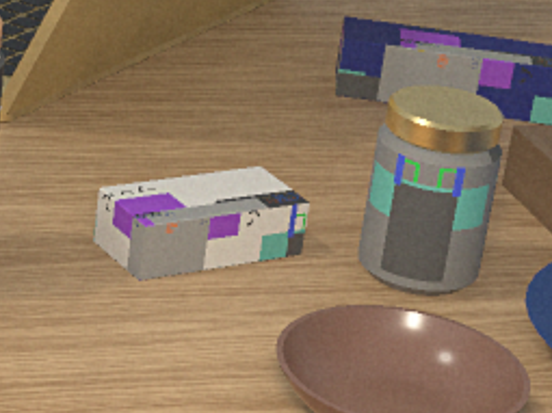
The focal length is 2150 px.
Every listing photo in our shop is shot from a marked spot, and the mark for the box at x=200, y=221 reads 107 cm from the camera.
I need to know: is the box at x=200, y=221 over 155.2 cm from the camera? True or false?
False.
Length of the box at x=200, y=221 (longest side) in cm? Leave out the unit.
11.1
